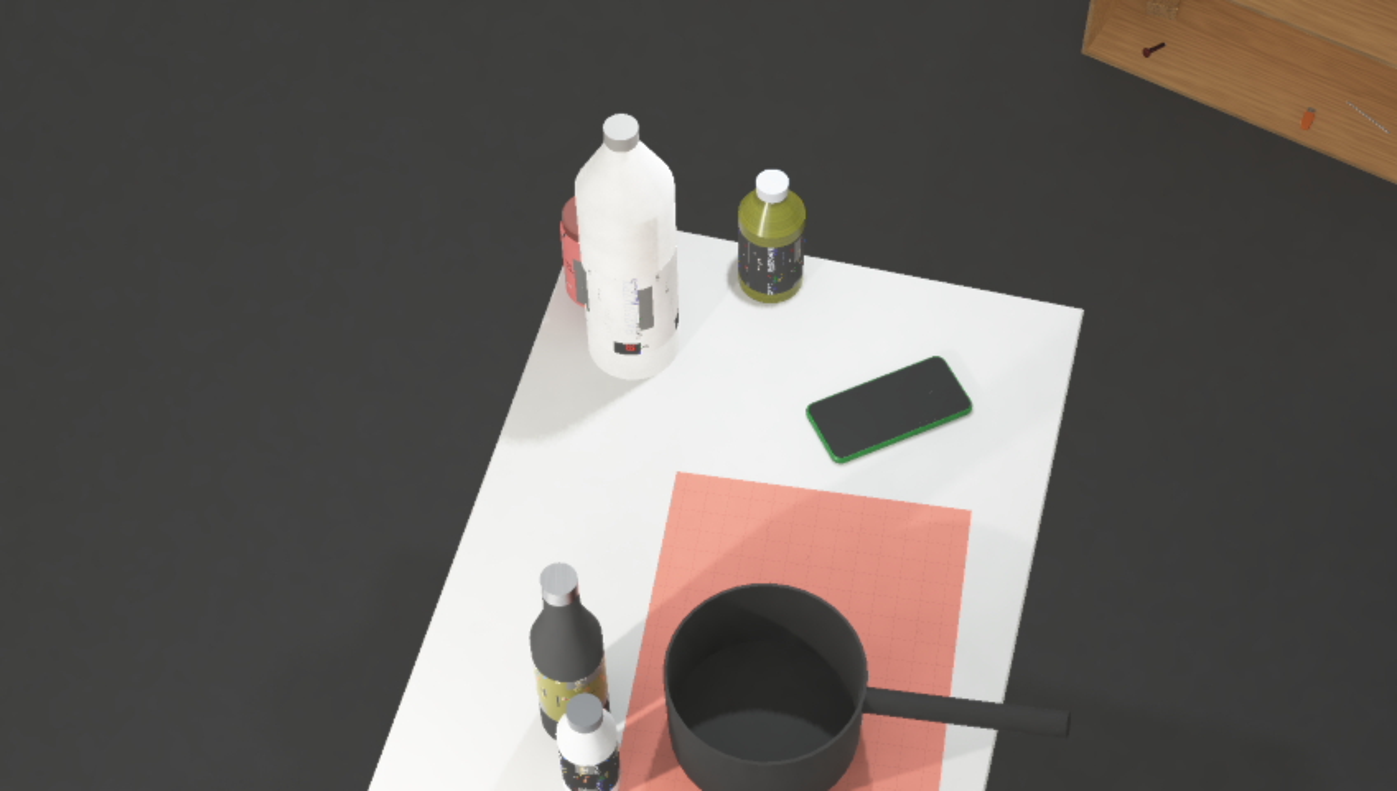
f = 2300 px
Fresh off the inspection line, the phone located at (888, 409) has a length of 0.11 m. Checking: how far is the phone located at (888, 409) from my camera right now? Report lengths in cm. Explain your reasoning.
True span = 11.0 cm (your figure)
Edges: (819, 436), (957, 382)
Apparent span = sqrt((957 - 819)^2 + (436 - 382)^2) = 148 px
Depth = focal length * true span / apparent span = 2300 * 11.0 / 148 = 170.9 cm
